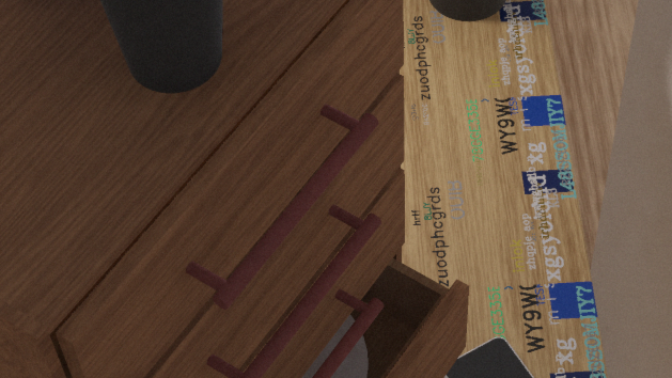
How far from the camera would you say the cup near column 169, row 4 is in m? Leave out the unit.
0.832
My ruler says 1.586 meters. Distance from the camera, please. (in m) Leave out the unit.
1.586
